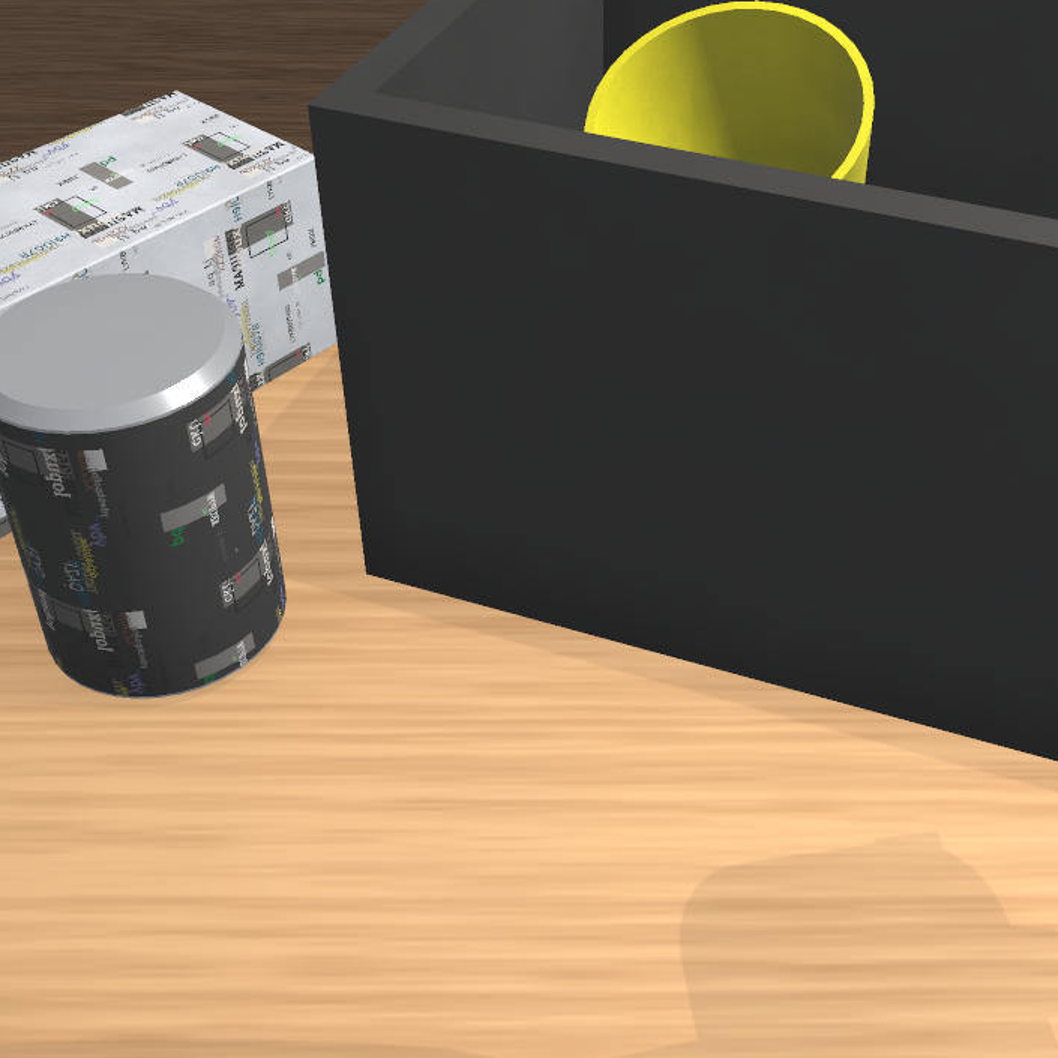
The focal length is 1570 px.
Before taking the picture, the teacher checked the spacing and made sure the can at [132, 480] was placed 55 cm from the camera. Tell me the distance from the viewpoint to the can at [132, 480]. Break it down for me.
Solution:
Depth ≈ 55.0 cm, as given
No estimate is needed, so the answer is 55.0 cm.
